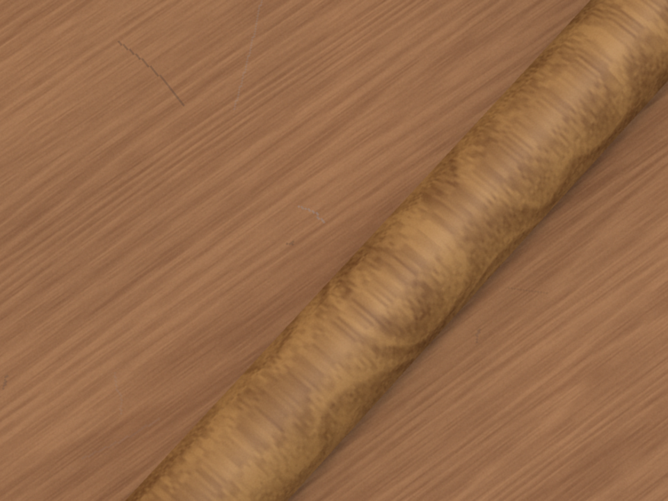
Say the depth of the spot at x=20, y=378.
453 mm.
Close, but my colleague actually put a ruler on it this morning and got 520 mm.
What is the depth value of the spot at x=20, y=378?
520 mm.
